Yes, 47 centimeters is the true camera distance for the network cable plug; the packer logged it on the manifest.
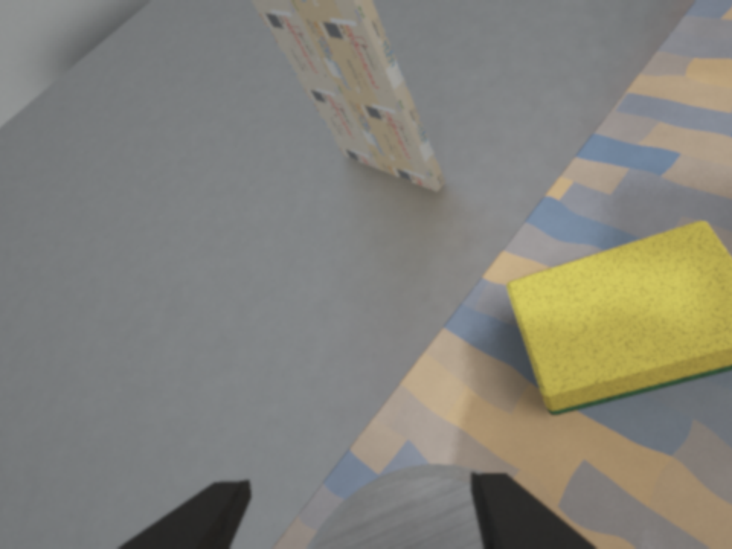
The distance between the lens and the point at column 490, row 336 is 25.1 centimeters.
